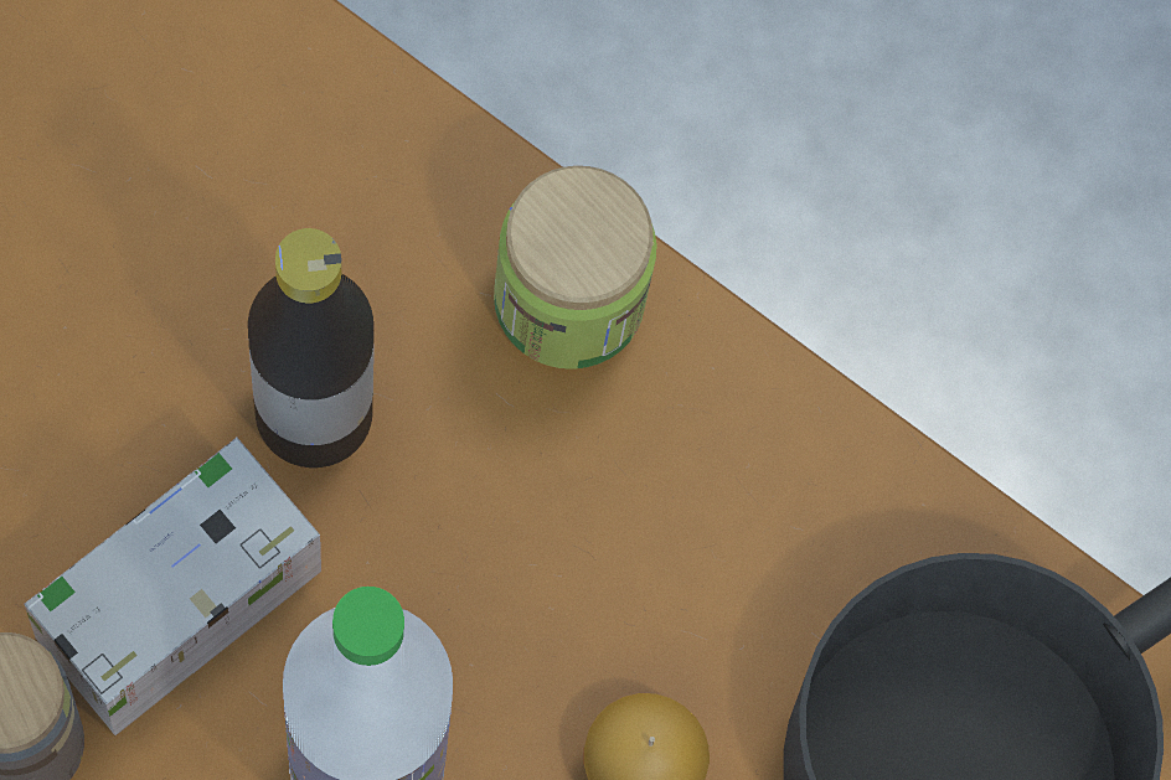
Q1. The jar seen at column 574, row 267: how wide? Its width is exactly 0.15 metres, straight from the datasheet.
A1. 0.15 metres

